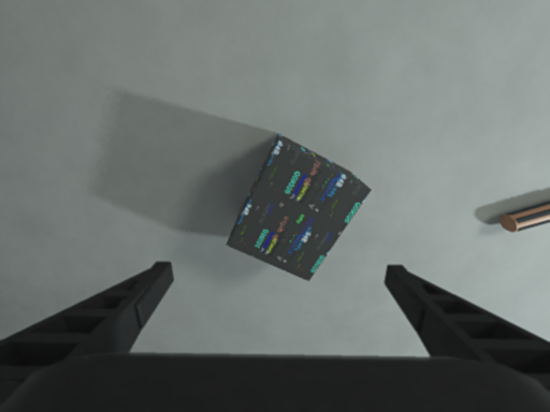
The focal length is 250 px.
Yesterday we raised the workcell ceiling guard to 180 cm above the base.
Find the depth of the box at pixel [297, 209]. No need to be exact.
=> Around 20 cm.
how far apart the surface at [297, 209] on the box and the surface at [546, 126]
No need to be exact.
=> Around 25 cm.
